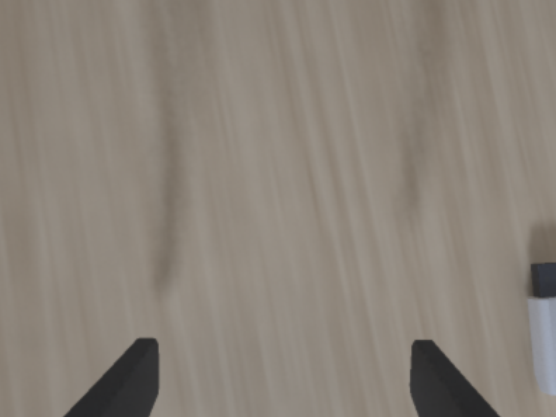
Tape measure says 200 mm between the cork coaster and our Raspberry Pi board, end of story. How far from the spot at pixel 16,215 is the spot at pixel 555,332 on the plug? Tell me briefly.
Somewhere around 183 mm.
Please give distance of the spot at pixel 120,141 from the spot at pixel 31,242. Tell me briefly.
42 mm or so.
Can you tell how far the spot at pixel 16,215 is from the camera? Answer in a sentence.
It's roughly 169 mm from the lens.
